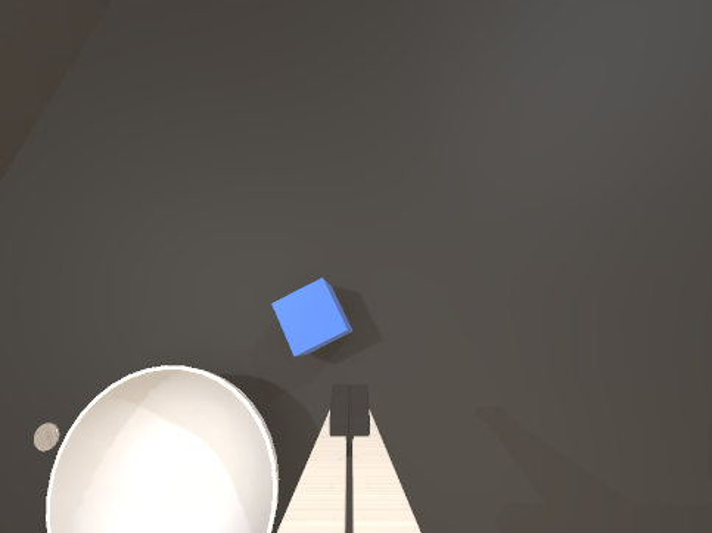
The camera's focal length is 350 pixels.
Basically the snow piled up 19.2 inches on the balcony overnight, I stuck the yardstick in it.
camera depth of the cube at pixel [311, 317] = 11 inches
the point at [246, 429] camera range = 11.8 inches
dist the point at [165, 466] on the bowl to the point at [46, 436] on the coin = 4.8 inches
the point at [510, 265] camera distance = 12.6 inches
